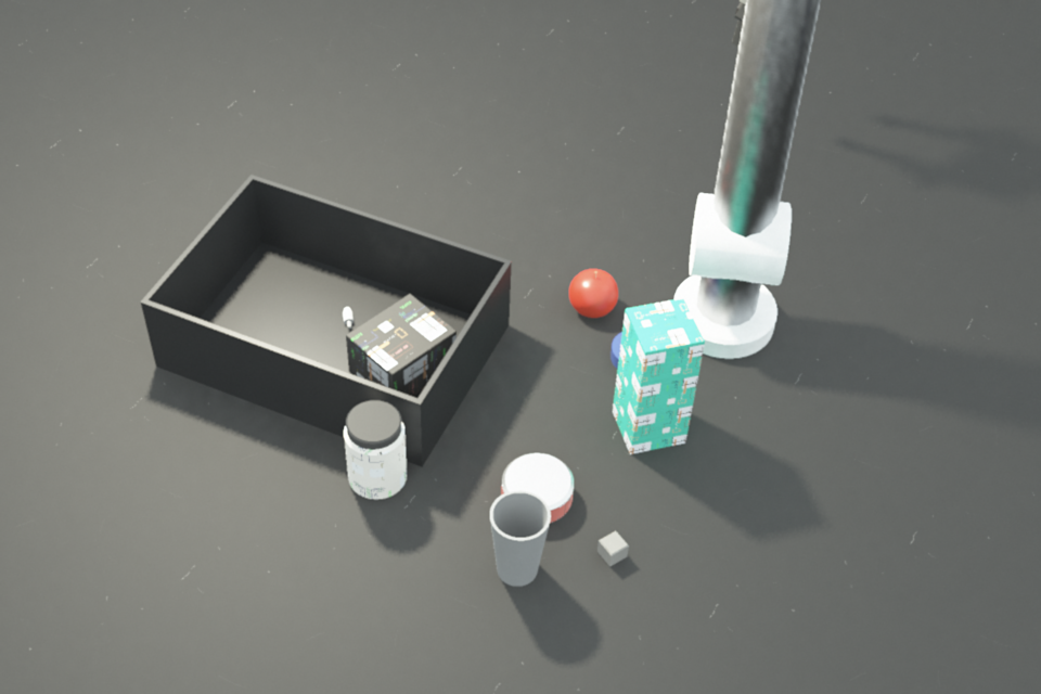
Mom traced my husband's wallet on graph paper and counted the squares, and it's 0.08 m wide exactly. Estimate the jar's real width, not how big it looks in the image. 0.07 m
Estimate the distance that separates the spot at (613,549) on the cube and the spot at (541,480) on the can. 0.12 m
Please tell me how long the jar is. 0.12 m
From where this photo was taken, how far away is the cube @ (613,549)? 1.62 m
